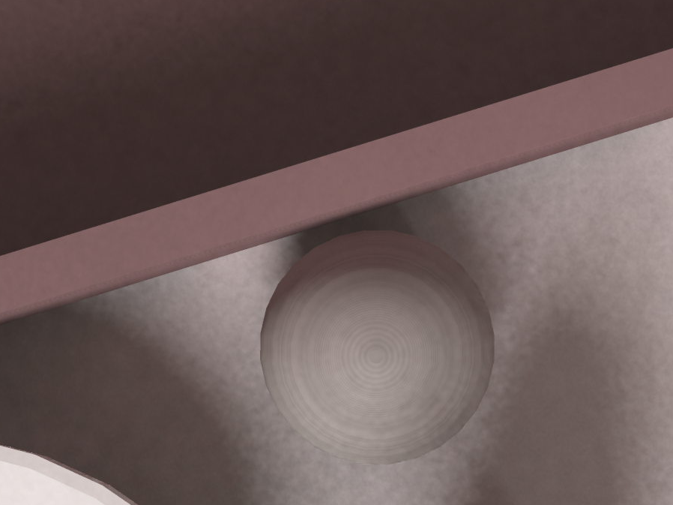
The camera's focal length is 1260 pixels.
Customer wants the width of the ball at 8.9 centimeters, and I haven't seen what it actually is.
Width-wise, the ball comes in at 5.1 centimeters.
